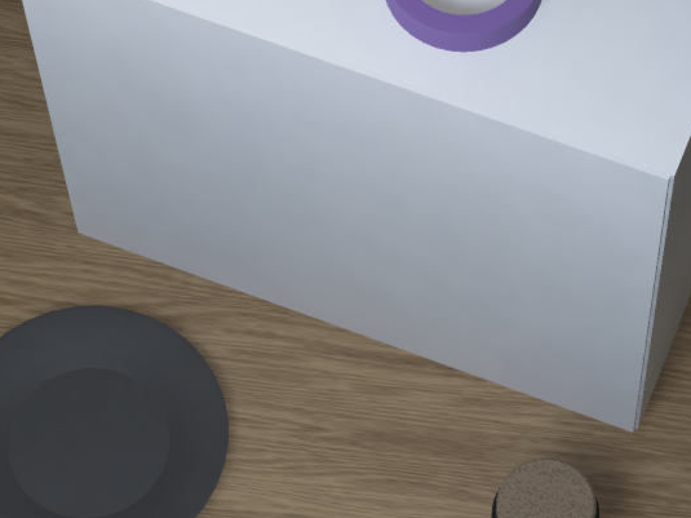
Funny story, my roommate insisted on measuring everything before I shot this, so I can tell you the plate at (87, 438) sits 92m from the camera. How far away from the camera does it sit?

That 92m doesn't fit this picture. I'd estimate 2.39m.

